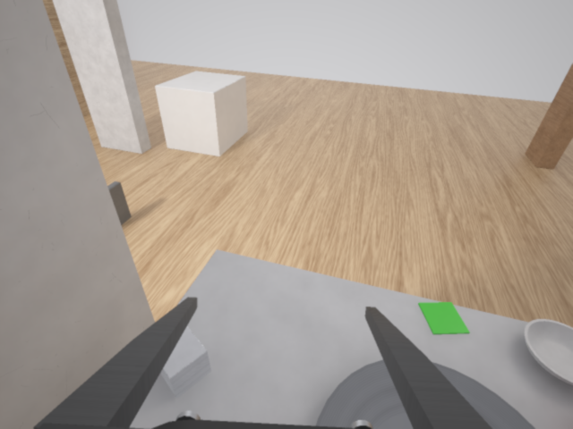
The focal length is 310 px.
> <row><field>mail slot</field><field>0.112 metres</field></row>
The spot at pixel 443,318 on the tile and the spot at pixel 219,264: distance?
Around 0.321 metres.
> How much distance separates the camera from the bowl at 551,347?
Close to 0.372 metres.
